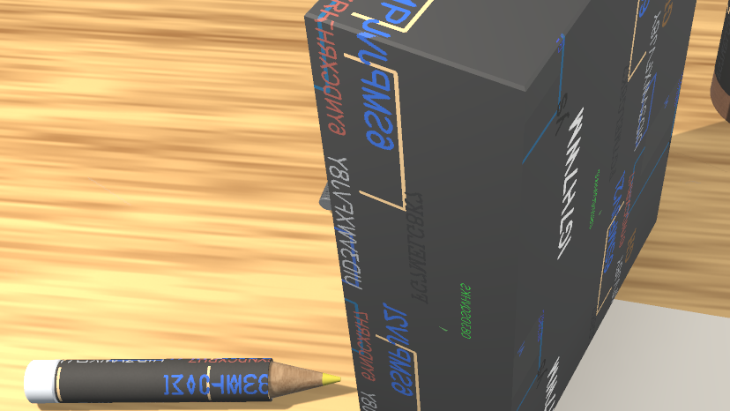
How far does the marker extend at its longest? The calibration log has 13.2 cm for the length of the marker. 13.2 cm
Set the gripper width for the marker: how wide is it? About 1.8 cm
